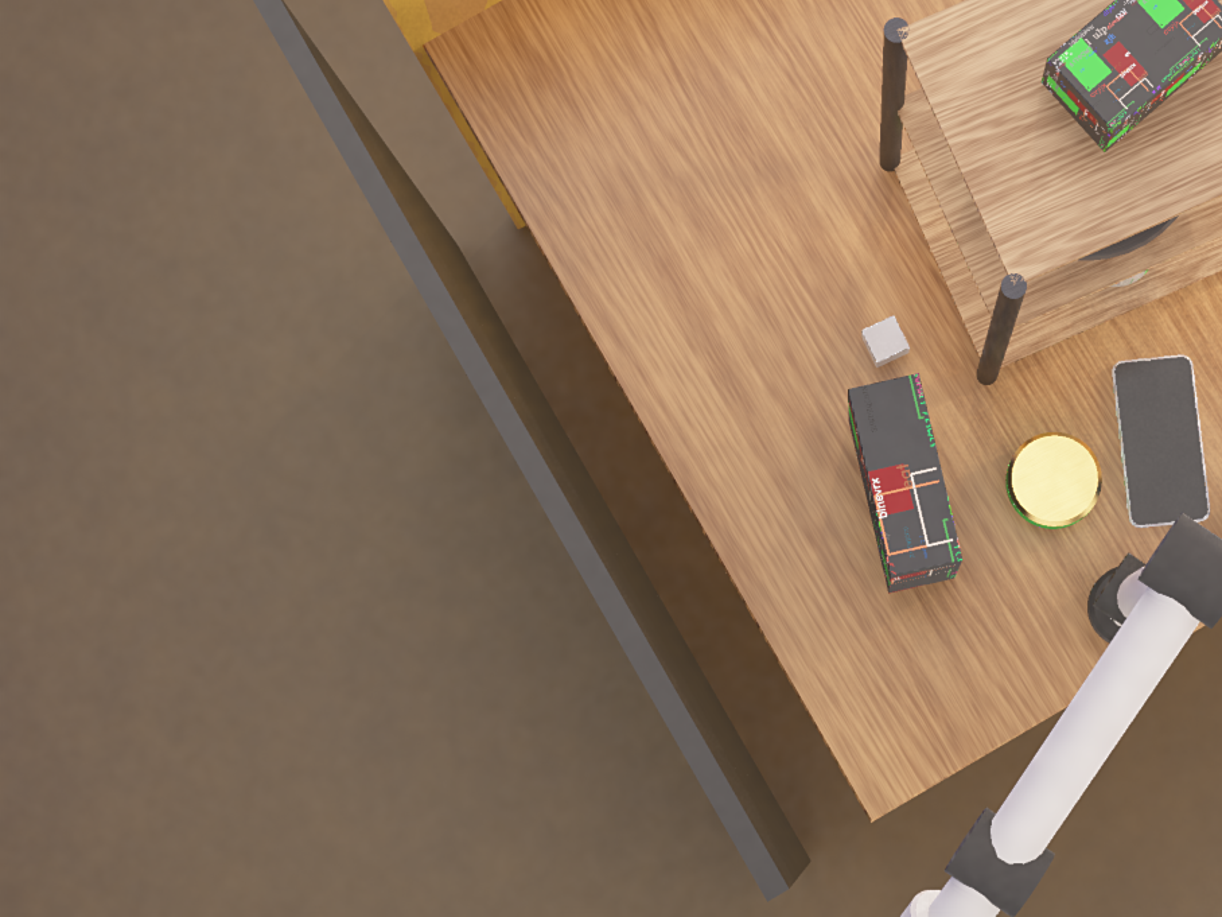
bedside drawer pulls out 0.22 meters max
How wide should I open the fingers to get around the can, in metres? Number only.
0.08
